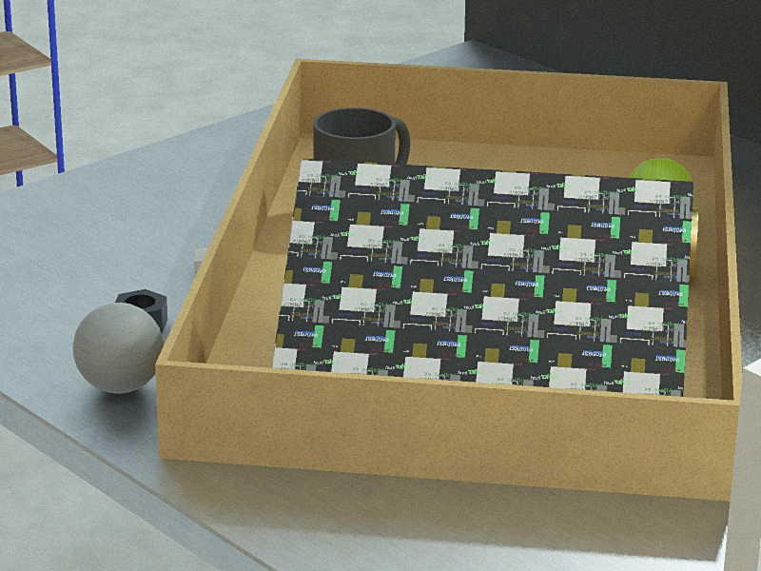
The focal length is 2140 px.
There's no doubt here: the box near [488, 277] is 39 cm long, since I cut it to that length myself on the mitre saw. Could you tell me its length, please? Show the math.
Real span = 39.0 cm (given)
There's nothing to calculate: the length is 39.0 cm.
